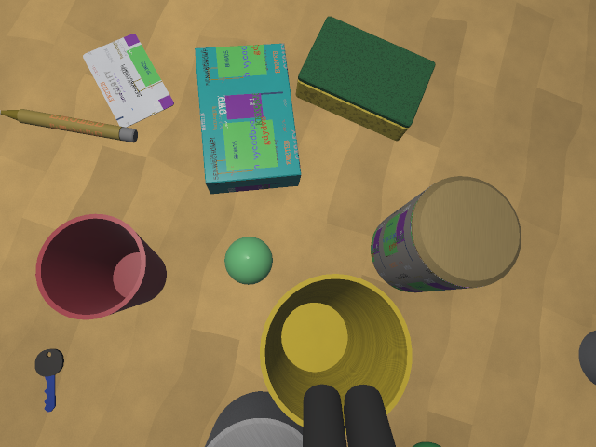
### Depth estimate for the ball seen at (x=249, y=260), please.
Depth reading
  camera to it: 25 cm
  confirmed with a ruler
25 cm

